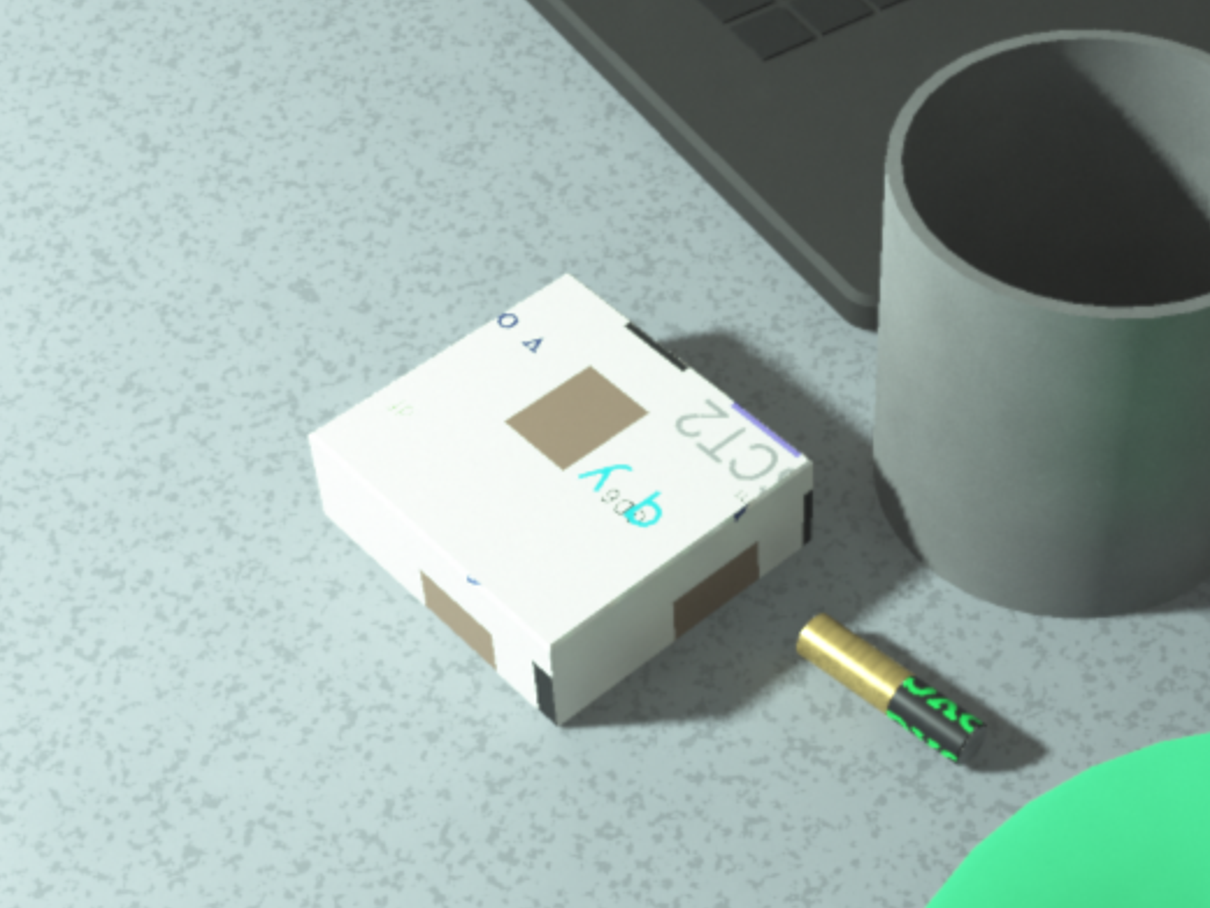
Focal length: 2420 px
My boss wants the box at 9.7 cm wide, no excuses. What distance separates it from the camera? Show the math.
Real size ≈ 7.9 cm
Opposite edges: (414, 595), (704, 381)
Apparent size = sqrt((704 - 414)^2 + (595 - 381)^2) = 360 px
Distance = focal length * real size / apparent size = 2420 * 7.9 / 360 = 53.1 cm
